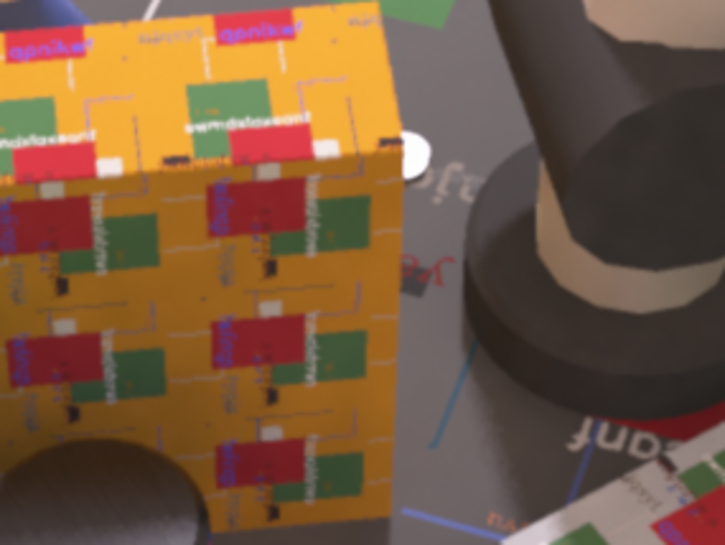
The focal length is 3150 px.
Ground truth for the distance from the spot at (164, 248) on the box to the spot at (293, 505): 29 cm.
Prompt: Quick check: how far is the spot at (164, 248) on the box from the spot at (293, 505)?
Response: 29 cm

